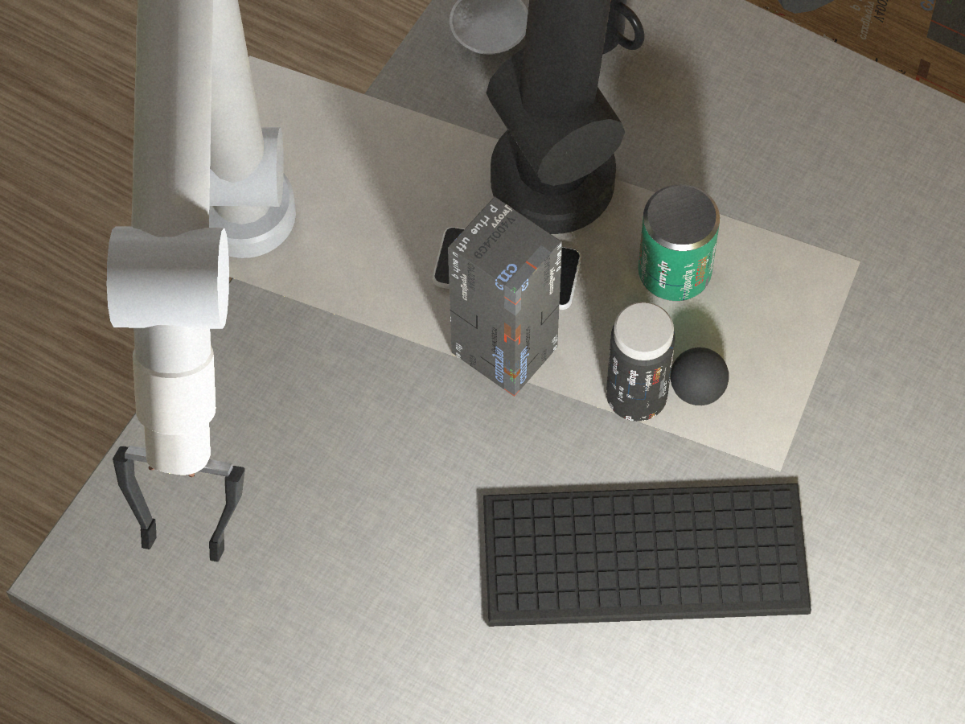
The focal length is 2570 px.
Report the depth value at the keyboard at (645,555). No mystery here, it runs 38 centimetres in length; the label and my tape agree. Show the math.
Actual size = 38.0 cm (from the question)
Opposite edges: (486, 560), (804, 548)
Size in the image = √((804 − 486)² + (560 − 548)²) = 318 px
Depth = focal length × actual size / size in the image = 2570 × 38.0 / 318 = 307.1 cm
